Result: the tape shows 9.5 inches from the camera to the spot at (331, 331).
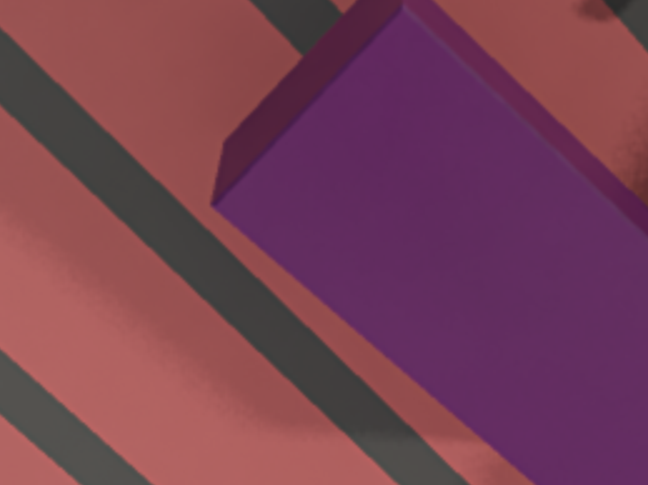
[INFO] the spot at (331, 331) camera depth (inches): 9.5
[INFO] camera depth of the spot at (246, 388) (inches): 9.6
